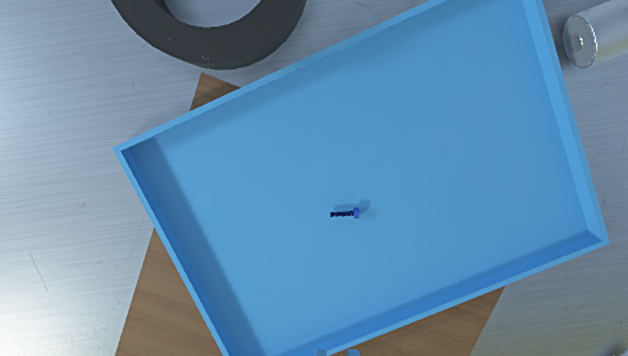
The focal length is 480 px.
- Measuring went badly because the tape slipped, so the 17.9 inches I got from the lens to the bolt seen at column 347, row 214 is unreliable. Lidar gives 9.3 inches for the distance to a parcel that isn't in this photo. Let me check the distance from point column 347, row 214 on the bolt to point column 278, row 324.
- 3.9 inches
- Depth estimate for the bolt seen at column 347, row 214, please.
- 12.8 inches
